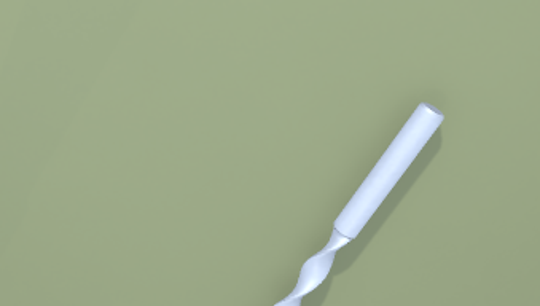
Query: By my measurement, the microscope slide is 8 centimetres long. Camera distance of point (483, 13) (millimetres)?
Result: 125
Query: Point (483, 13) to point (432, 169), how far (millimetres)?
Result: 25
